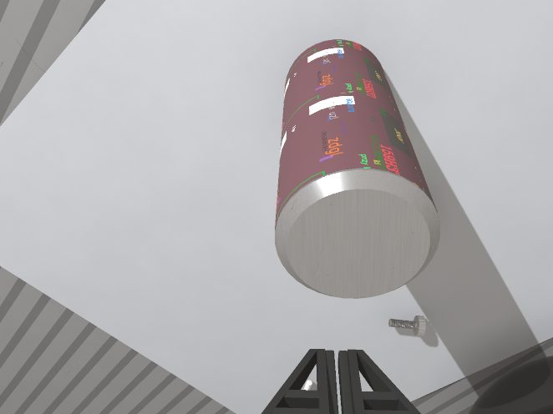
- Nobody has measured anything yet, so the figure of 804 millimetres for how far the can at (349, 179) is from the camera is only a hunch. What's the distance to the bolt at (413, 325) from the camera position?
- 360 millimetres
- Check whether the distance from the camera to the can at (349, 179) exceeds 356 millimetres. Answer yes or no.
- no
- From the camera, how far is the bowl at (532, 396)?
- 325 millimetres
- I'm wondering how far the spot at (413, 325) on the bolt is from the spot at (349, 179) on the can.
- 245 millimetres
